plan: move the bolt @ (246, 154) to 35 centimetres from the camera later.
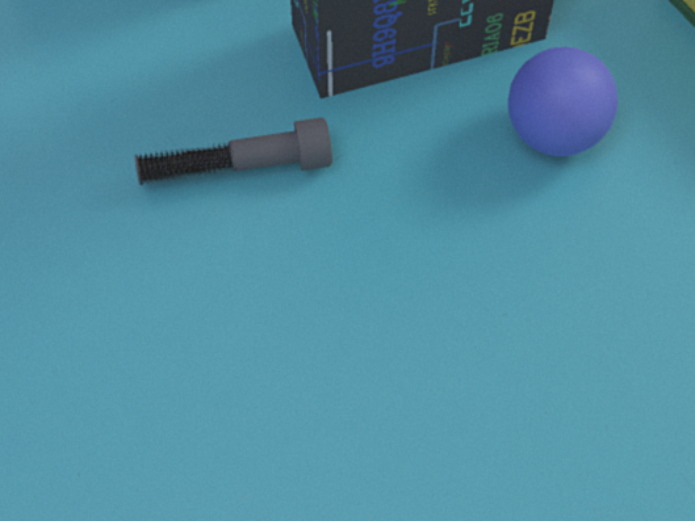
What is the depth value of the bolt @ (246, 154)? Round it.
46 centimetres.
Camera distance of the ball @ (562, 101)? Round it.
45 centimetres.
